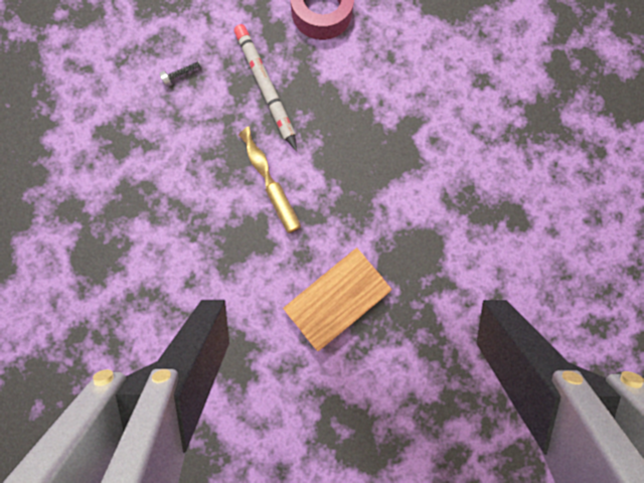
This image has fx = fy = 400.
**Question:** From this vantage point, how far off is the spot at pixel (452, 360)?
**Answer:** approximately 31.1 centimeters

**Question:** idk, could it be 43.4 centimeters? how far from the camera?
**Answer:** approximately 31.1 centimeters

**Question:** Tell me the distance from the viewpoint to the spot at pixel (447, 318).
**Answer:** approximately 31.4 centimeters

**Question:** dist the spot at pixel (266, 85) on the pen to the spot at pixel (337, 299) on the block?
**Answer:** approximately 17.6 centimeters

